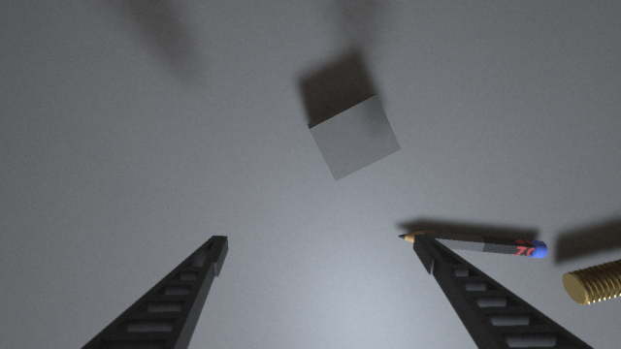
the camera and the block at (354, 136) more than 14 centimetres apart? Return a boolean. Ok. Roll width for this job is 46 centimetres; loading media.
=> True
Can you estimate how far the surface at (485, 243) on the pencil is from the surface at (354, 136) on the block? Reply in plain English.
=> I get 11 centimetres.
